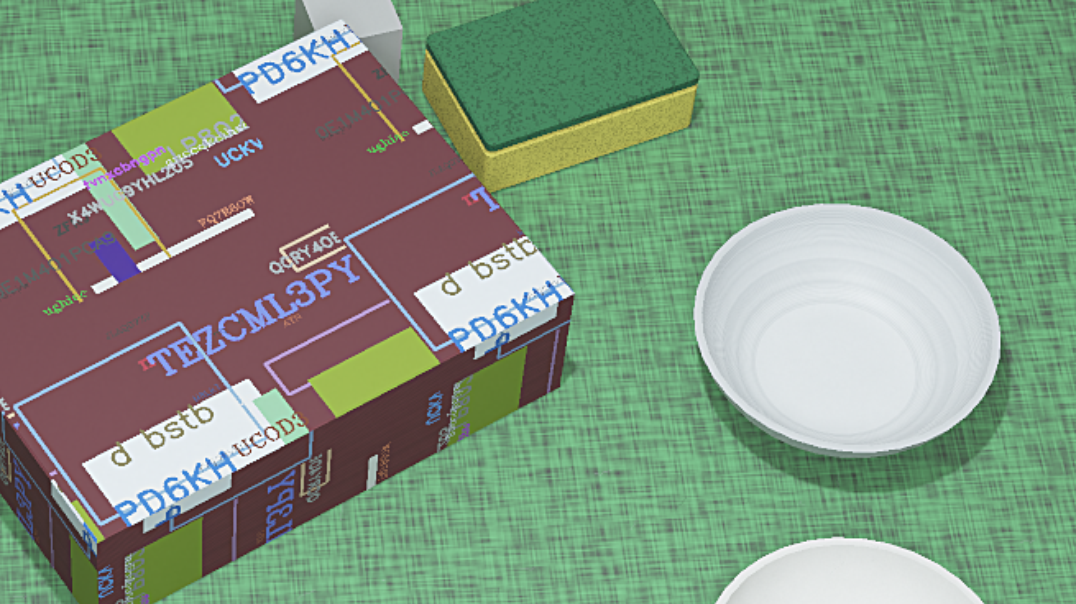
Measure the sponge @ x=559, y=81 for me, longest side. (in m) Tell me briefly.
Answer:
Roughly 0.1 m.
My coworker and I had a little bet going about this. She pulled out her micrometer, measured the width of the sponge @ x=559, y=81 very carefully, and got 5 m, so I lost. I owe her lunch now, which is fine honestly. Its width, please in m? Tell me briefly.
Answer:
I think there's been a mix-up: it looks like 0.07 m, not 5 m.
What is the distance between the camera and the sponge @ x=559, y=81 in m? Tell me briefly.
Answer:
That's 1.4 m.
